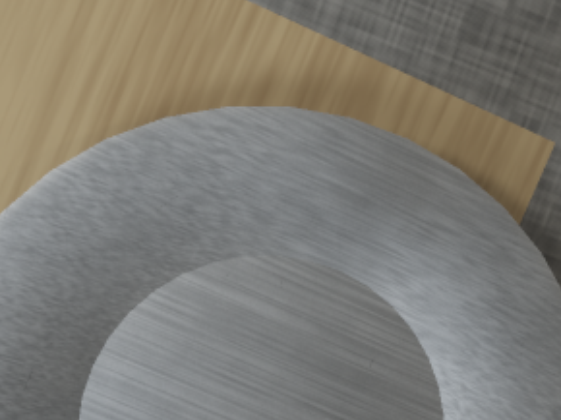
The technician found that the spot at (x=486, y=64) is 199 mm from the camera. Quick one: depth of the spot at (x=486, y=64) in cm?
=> 19.9 cm.
